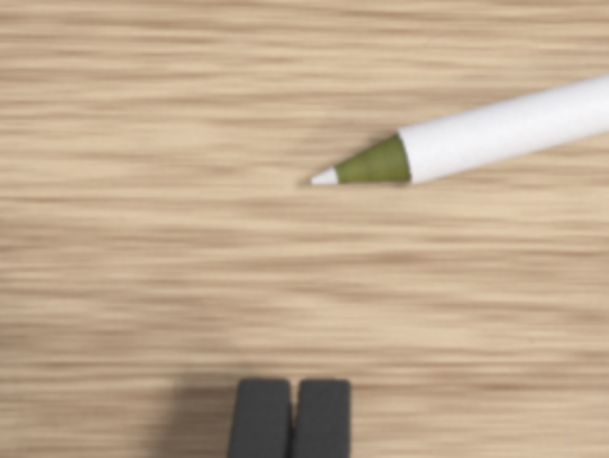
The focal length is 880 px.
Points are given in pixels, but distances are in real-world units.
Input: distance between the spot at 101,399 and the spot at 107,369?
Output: 0.5cm.
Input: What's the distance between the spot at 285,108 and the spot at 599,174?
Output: 6.3cm.
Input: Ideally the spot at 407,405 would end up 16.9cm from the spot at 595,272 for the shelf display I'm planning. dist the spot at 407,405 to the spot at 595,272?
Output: 4.2cm.
